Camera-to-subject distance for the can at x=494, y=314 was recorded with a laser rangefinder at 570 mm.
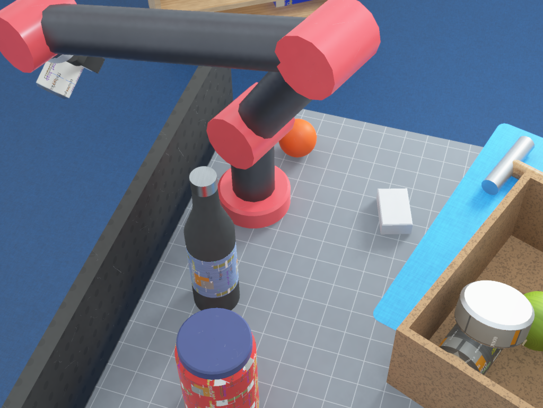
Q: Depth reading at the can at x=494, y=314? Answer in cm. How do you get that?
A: Distance from the camera = 57.0 cm (your figure)
So the depth is 57.0 cm.
